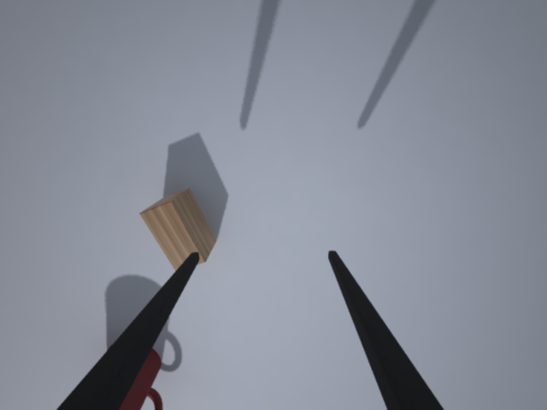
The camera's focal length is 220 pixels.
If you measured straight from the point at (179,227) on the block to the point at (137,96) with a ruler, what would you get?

My estimate is 0.126 metres.

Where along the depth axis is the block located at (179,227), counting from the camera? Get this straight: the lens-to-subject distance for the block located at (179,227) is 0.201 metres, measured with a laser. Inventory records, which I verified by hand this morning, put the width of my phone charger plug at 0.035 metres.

The depth is 0.201 metres.

